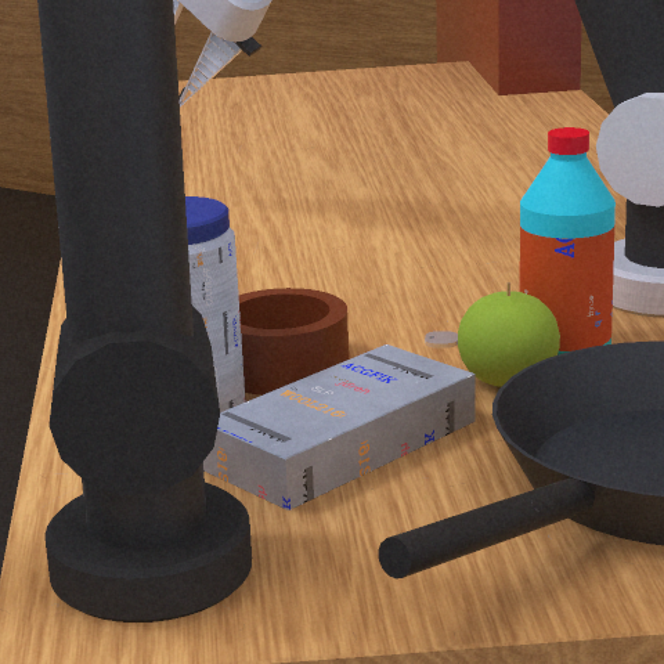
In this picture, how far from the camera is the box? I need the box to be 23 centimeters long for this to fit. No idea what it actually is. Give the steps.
Physical size ~ 19.4 cm
Edge pixels: (217, 477), (468, 372)
Size in pixels = sqrt((468 - 217)**2 + (477 - 372)**2) = 272 px
Focal length ~ 1580 px
Distance from the camera = focal length * physical size / size in pixels = 1580 * 19.4 / 272 = 112.7 cm
